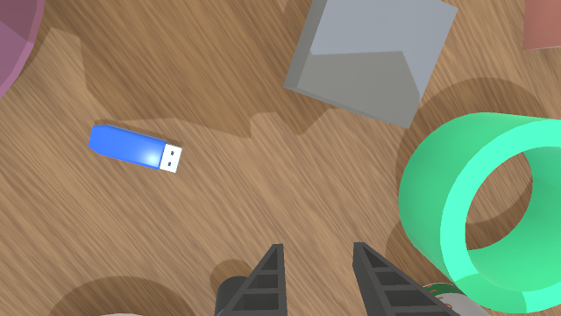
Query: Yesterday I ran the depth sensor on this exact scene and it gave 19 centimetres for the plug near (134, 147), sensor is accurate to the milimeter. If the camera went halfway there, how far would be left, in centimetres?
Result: 9.5 centimetres
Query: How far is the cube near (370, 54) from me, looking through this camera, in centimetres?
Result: 14.9 centimetres
